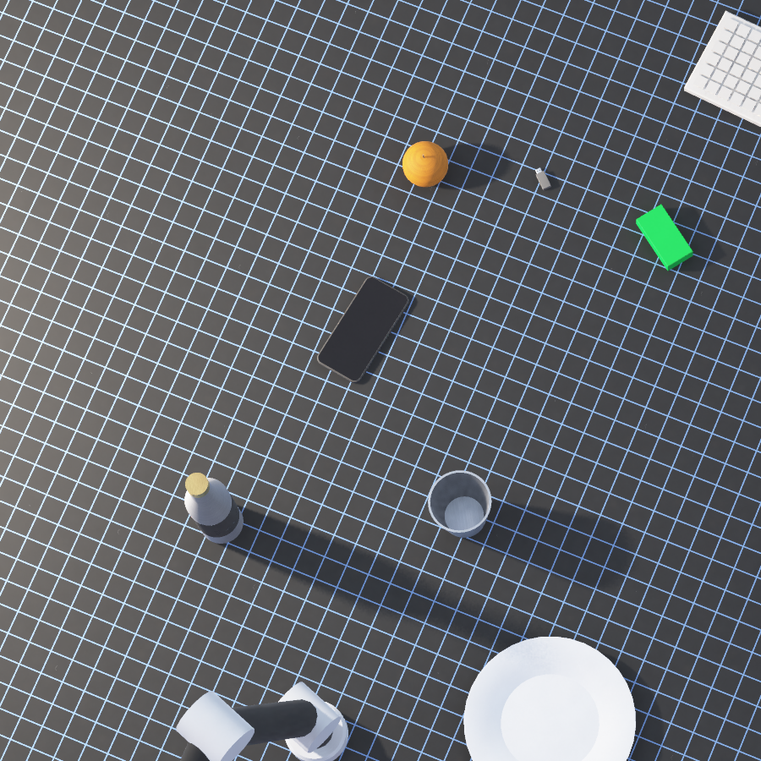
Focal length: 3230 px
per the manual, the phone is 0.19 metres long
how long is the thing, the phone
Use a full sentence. The true length of the phone, not its pixel size, is 0.19 metres.
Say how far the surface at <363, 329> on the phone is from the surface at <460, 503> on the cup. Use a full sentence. The direct distance between the surface at <363, 329> on the phone and the surface at <460, 503> on the cup works out to 0.37 metres.
